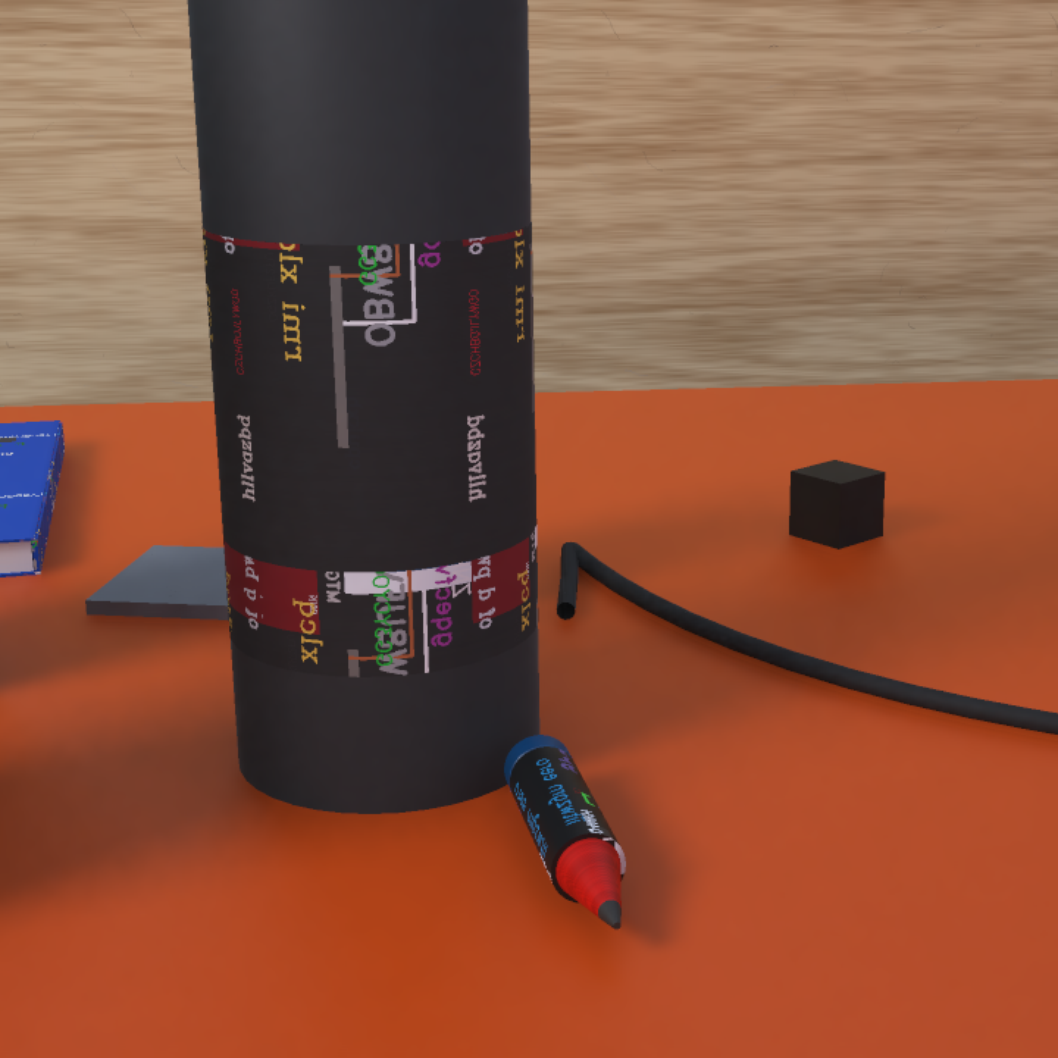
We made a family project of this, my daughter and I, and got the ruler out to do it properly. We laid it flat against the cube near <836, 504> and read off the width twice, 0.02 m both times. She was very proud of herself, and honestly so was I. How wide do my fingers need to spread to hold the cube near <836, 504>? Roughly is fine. 0.02 m.
